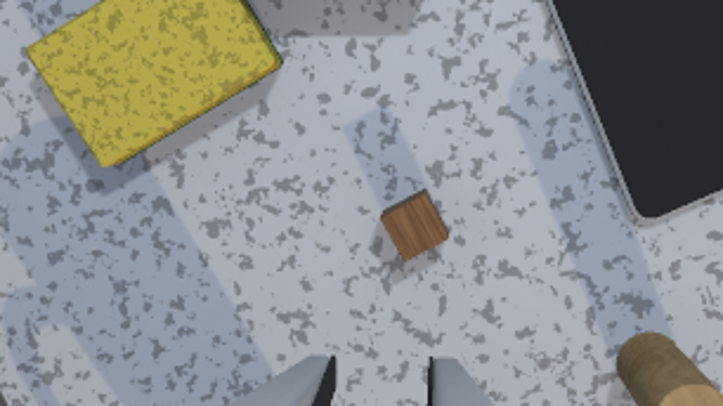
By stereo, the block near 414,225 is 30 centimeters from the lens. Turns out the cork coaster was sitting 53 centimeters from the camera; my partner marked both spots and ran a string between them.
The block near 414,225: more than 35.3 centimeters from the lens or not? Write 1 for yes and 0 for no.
0
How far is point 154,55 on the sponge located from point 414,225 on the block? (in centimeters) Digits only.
10.5
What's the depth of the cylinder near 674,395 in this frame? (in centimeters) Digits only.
26
